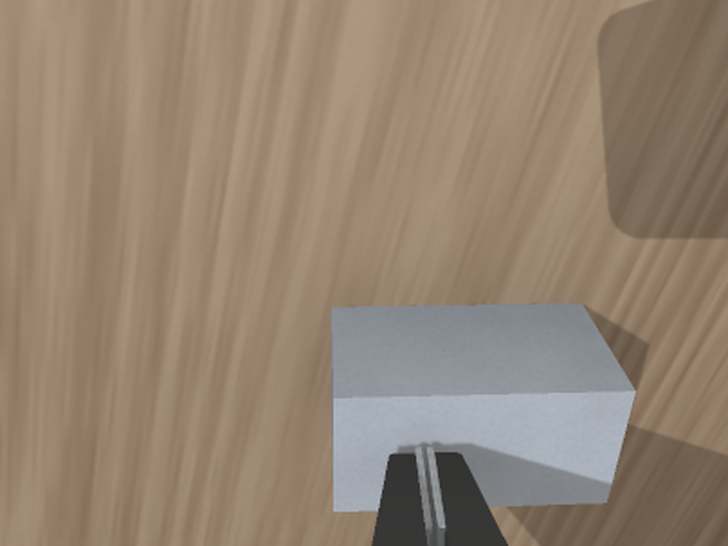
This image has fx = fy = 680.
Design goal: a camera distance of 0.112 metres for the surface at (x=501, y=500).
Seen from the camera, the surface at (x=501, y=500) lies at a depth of 0.115 metres.
